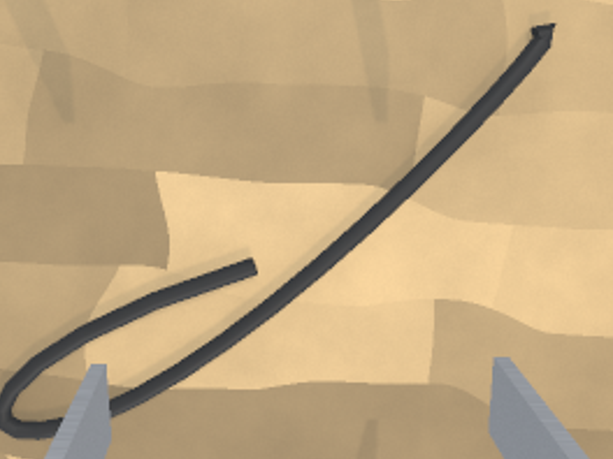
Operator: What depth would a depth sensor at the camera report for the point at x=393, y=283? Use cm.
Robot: Around 25.6 cm
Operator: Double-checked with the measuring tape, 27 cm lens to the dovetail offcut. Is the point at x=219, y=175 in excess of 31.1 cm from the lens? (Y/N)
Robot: N
